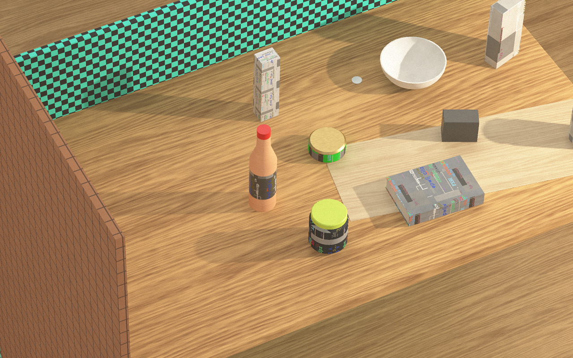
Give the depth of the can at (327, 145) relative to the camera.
Approx. 5.18 m.

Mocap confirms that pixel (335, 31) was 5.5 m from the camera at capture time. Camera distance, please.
5.5 m.

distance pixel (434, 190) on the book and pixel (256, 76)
Approx. 0.48 m.

